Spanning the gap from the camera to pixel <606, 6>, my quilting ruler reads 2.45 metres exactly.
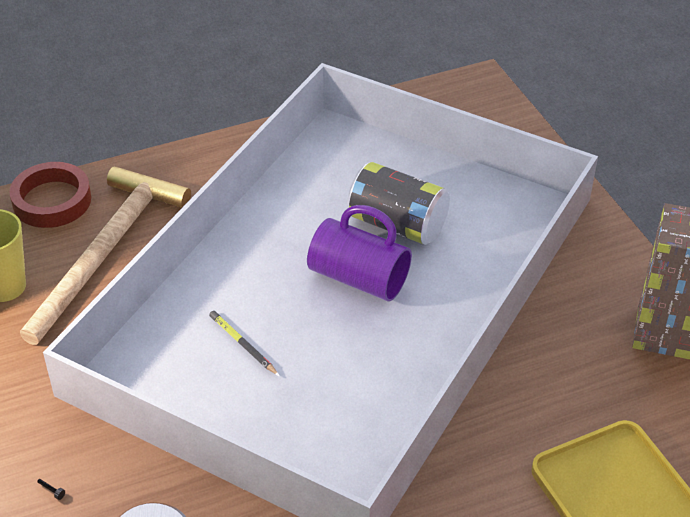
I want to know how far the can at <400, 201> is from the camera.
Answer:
About 1.21 metres
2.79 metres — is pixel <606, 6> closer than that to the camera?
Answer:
Yes
